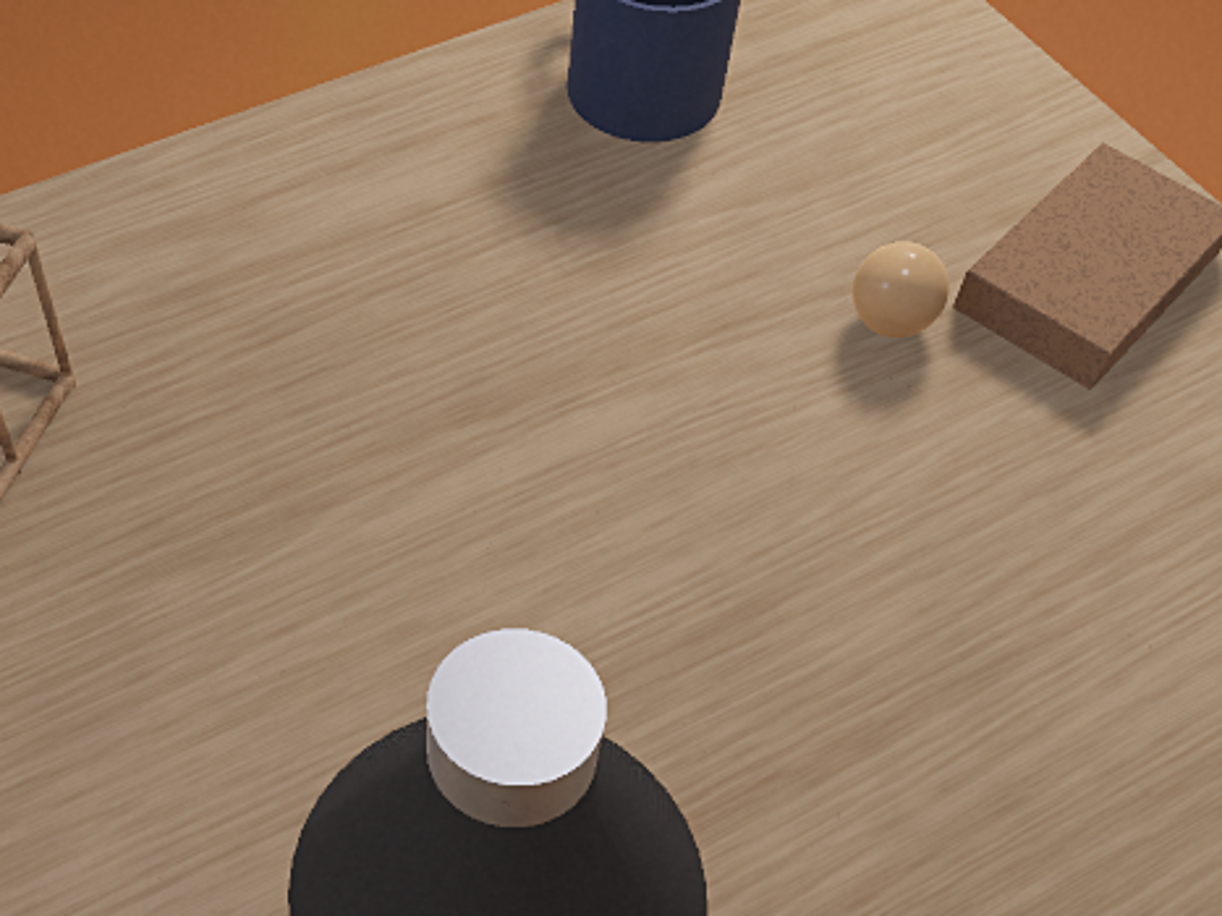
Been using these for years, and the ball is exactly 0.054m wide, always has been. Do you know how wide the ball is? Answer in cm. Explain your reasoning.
Physical size ≈ 5.4 cm, as given
So the width is 5.4 cm.
